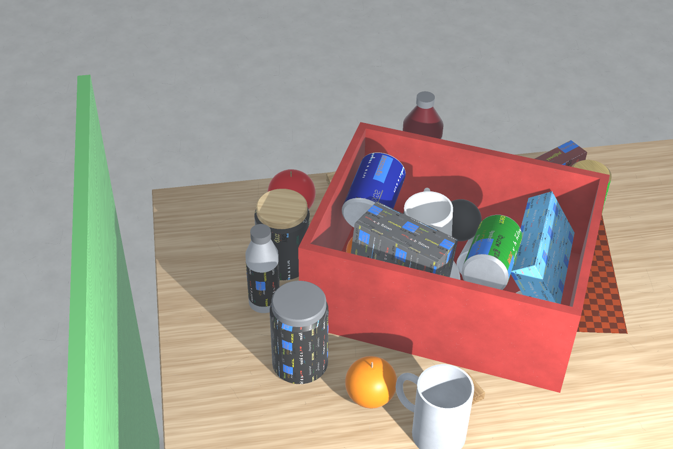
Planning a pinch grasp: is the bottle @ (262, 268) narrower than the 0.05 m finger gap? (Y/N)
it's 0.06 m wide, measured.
N.
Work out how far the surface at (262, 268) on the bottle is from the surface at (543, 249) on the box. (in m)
0.53
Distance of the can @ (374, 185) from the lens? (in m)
2
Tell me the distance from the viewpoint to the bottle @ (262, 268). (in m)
1.96
